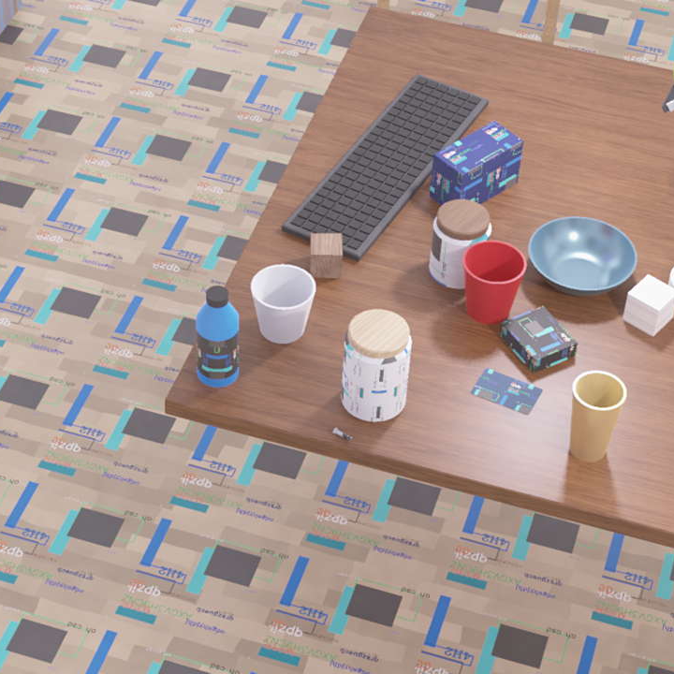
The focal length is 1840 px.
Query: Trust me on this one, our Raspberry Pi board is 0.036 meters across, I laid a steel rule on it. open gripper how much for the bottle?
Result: 0.05 meters
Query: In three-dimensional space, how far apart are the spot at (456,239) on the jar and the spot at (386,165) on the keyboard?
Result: 0.28 meters
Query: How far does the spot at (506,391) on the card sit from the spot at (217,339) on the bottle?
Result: 0.4 meters
